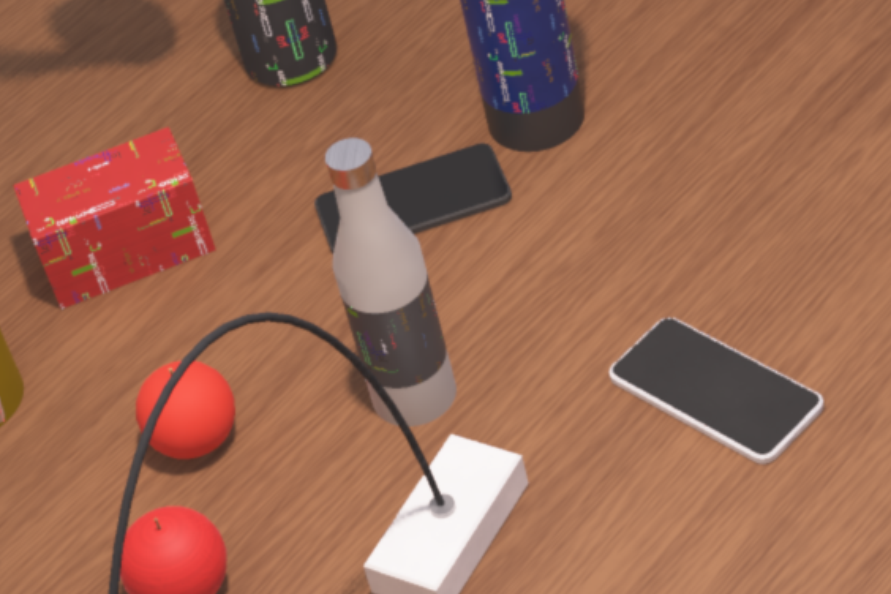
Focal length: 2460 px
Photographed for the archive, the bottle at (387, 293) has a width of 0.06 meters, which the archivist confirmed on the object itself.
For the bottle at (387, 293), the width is 0.06 meters.
